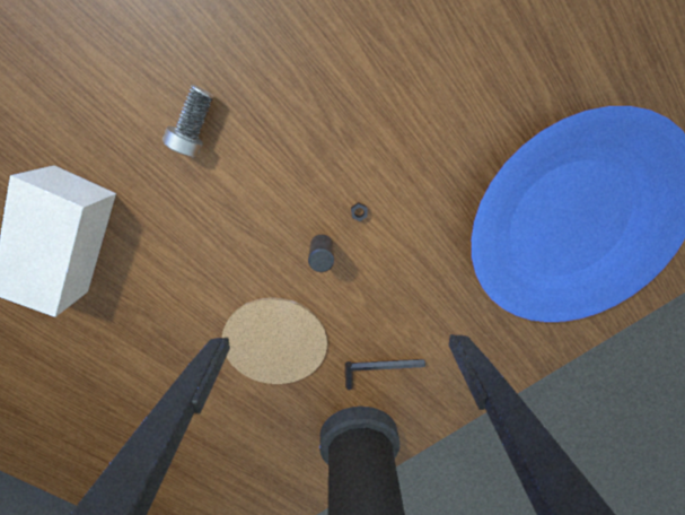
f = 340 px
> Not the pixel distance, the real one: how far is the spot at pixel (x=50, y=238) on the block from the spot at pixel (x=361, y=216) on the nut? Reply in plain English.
Approximately 22.8 cm.
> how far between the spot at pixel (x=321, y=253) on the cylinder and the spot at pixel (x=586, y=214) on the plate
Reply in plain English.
Looks like 22.7 cm.
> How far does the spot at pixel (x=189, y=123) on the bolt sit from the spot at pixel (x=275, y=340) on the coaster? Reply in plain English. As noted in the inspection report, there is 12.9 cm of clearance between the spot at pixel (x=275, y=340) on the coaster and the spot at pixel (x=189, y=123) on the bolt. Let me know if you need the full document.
I get 12.9 cm.
